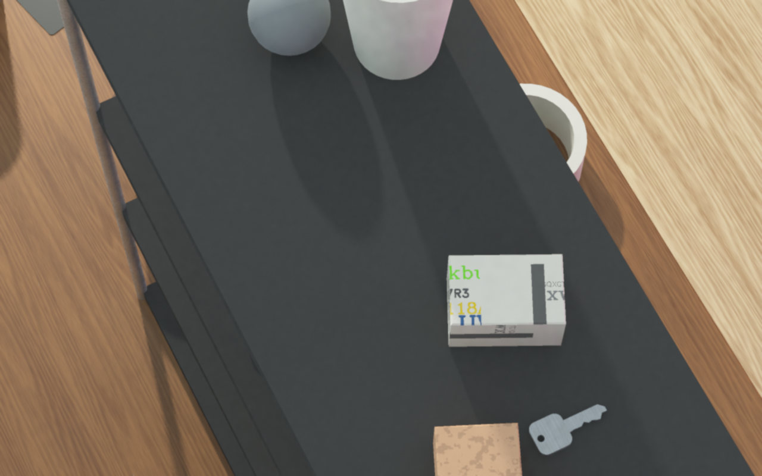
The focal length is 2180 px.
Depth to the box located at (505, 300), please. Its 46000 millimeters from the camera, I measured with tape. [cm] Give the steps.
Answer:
46000 millimeters can't be right, so I'll go by the picture.
Real size ≈ 6.2 cm
Opposite edges: (448, 301), (564, 299)
Size in pixels = √((564 − 448)² + (301 − 299)²) = 116 px
Depth = focal length × real size ÷ size in pixels = 2180 × 6.2 ÷ 116 = 116.5 cm
